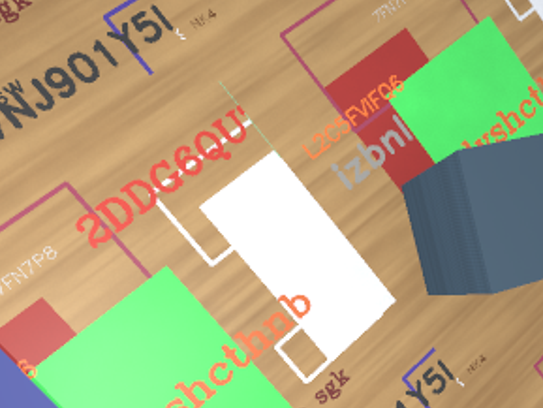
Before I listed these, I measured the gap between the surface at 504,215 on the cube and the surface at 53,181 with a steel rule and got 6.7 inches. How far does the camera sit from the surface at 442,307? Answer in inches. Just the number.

7.7

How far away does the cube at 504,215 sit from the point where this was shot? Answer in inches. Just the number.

6

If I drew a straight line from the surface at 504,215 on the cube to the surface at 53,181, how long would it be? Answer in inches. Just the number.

6.7

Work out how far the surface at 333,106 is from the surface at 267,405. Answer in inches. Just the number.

5.3

